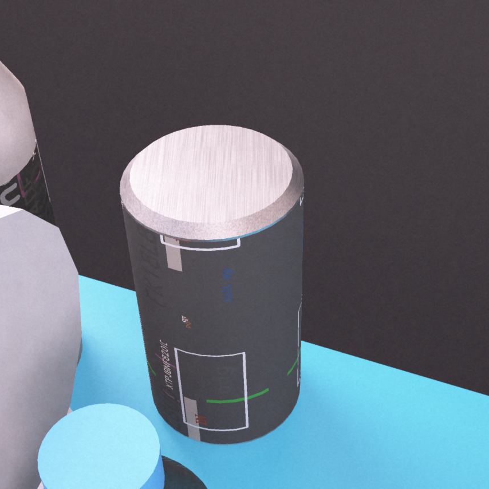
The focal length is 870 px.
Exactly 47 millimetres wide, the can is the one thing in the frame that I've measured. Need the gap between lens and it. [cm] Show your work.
Real span = 4.7 cm, as given
Opposite edges: (134, 285), (302, 285)
Apparent span = 302 - 134 = 168 px
Depth = focal length × real span / apparent span = 870 × 4.7 / 168 = 24.3 cm
